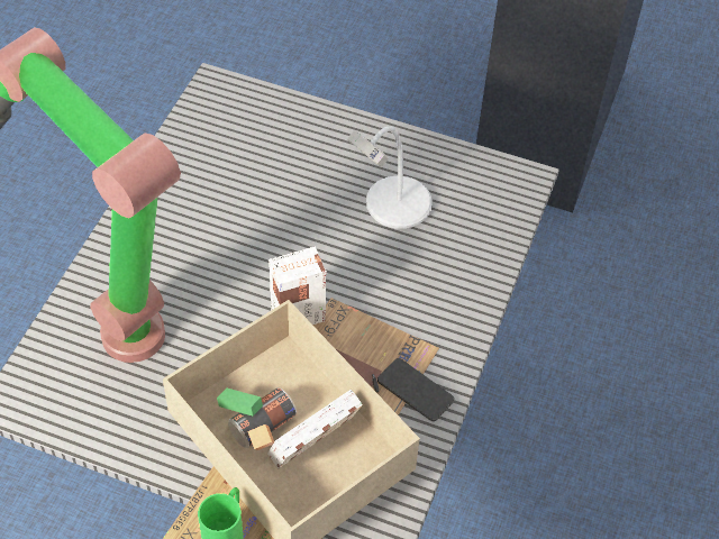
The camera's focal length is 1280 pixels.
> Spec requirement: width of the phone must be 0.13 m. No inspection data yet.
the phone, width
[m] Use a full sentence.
Edge to edge, the phone spans 0.07 m.
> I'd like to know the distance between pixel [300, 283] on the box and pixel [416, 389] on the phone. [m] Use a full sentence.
The straight-line distance between pixel [300, 283] on the box and pixel [416, 389] on the phone is 0.31 m.
